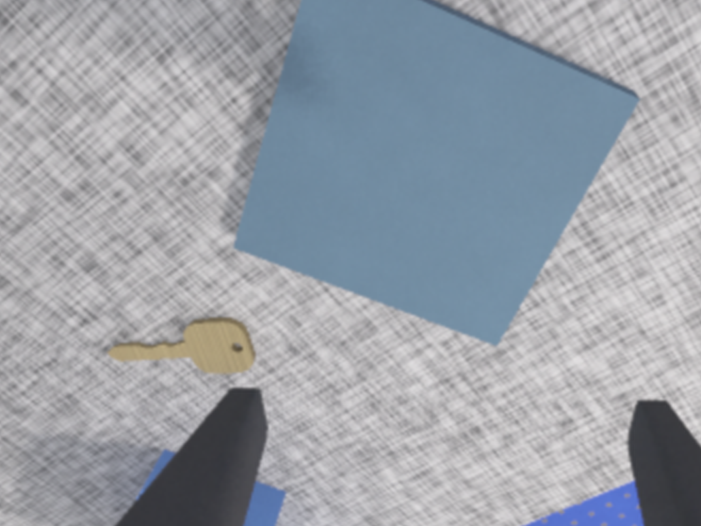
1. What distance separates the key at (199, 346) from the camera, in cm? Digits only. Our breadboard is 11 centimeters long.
23.3
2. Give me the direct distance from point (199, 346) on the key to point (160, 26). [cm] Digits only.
10.1
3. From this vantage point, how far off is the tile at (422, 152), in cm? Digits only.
17.9
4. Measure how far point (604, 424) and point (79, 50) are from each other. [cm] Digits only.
19.6
